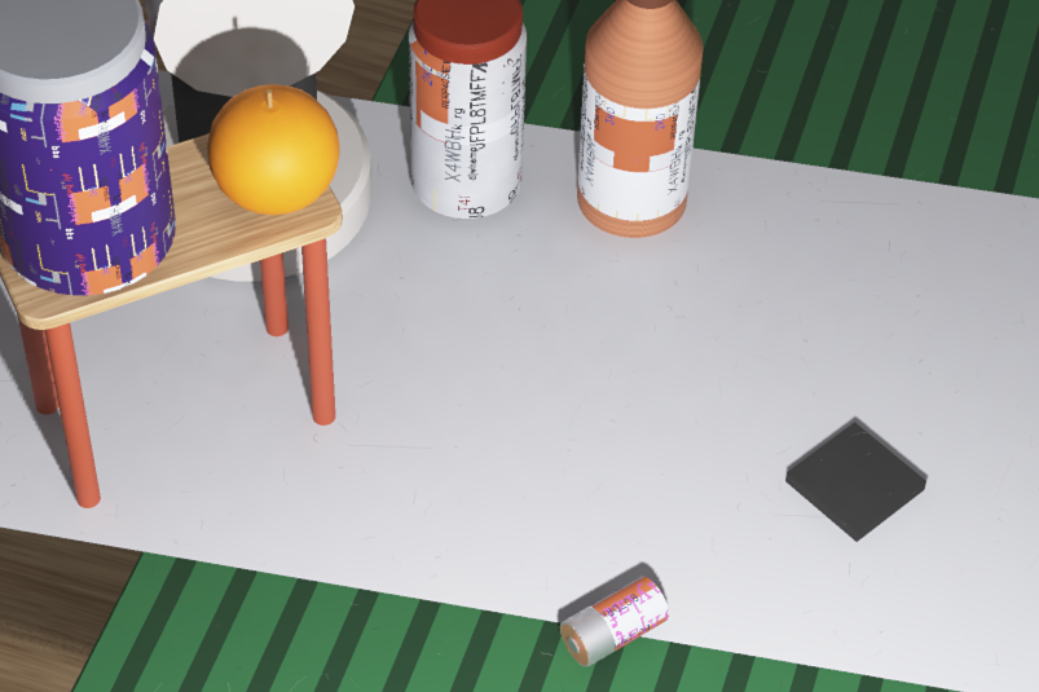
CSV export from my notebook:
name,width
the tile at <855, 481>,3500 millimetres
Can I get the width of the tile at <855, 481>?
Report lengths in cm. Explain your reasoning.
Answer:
3500 millimetres can't be right, so I'll go by the picture.
Distance from the camera ≈ 134.2 cm
Endpoints: (818, 448), (892, 512)
Apparent size = √((892 - 818)² + (512 - 448)²) = 98 px
Focal length ≈ 2520 px
Real size = distance from the camera × apparent size / focal length = 134.2 × 98 / 2520 = 5.2 cm
